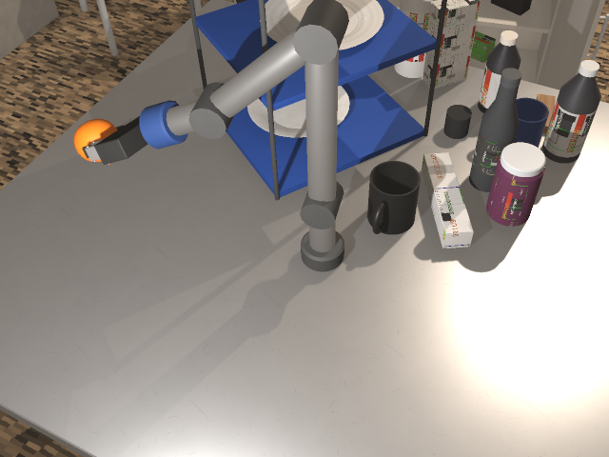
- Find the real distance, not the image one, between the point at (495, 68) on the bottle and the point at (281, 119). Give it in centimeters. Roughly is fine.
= 41
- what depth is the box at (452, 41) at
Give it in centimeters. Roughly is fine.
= 134
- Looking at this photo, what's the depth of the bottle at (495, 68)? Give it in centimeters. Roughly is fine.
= 128
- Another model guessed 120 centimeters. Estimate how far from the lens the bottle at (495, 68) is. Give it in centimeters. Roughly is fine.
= 128
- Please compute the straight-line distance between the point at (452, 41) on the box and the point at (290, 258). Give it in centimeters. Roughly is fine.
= 55
